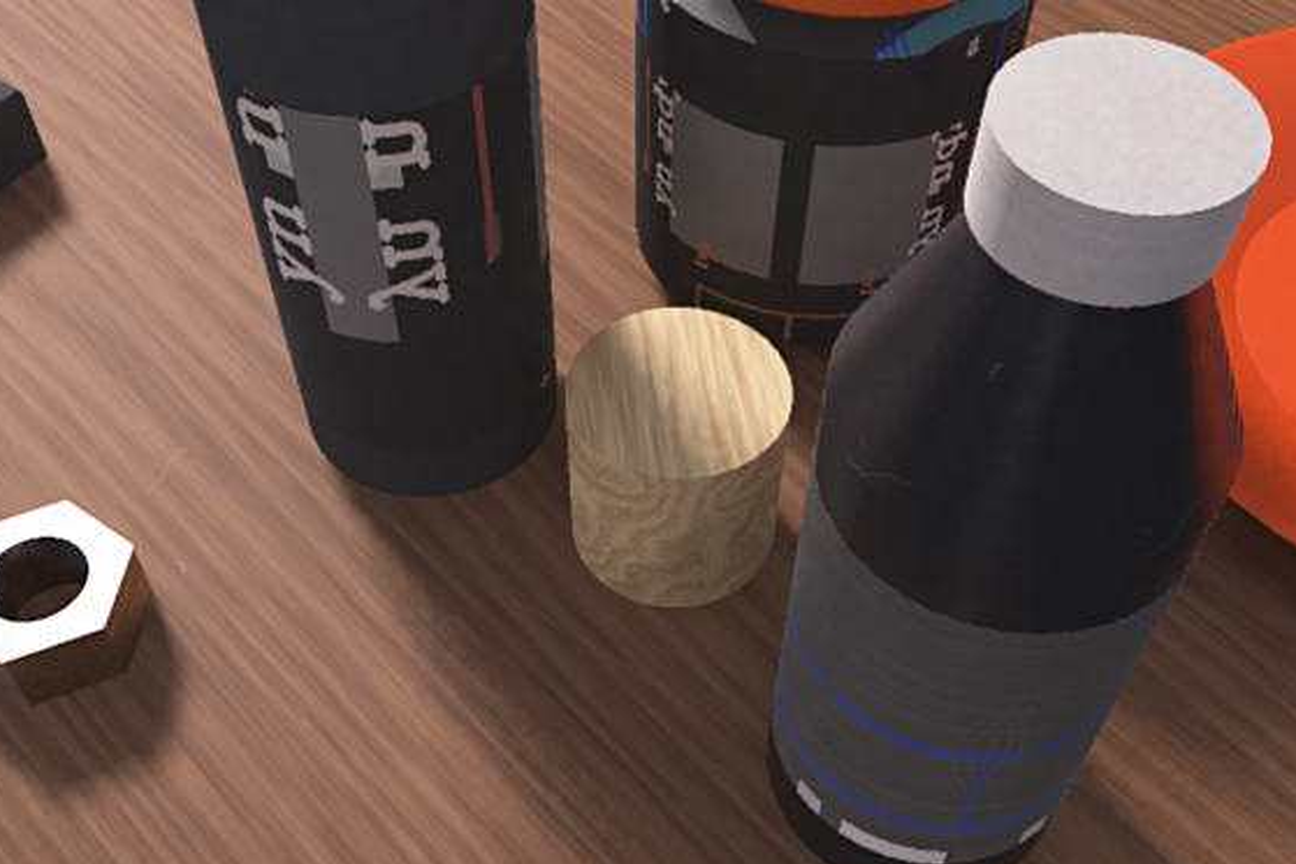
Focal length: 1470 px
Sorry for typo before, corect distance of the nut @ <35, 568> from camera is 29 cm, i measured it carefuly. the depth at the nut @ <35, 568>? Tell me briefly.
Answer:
29 cm, as you mentioned.
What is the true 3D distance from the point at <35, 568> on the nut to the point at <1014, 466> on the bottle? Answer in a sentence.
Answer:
It comes to 20.2 cm.
